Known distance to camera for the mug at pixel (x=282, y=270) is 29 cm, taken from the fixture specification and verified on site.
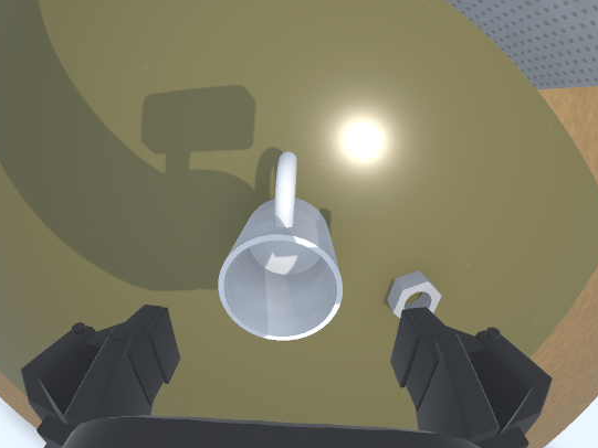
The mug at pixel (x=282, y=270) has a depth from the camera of 29 cm.
